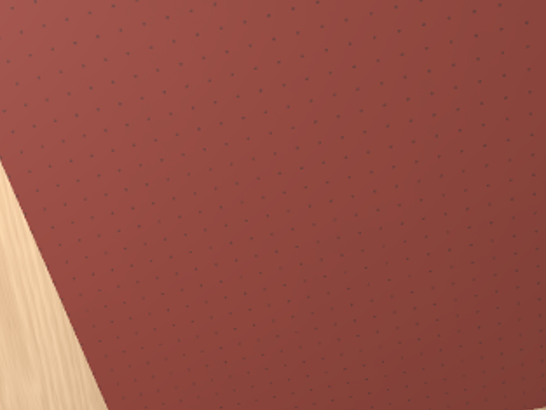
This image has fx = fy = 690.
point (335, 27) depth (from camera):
35 cm
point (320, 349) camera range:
44.3 cm
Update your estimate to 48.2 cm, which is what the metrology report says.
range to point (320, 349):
48.2 cm
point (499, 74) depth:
40.3 cm
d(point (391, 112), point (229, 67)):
9.8 cm
